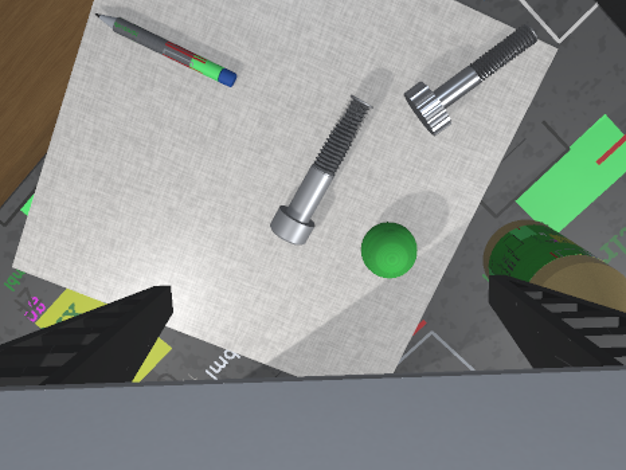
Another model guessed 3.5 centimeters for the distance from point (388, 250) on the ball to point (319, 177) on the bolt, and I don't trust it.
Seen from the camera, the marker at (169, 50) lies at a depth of 33.8 centimeters.
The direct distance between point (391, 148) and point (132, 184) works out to 20.5 centimeters.
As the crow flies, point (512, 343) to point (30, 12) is 124.7 centimeters.
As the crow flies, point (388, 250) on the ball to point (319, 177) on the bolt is 7.3 centimeters.
